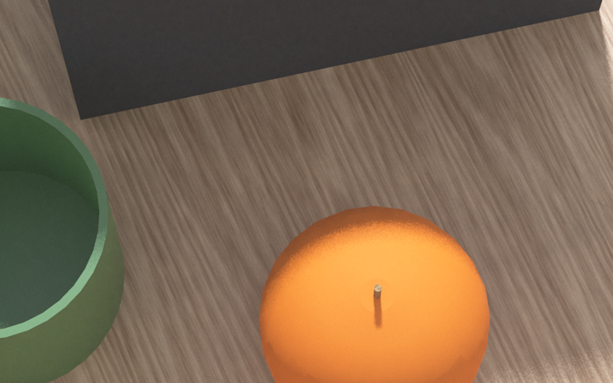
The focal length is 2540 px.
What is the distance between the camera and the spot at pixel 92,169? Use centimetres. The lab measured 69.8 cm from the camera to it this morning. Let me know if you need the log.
69.8 cm

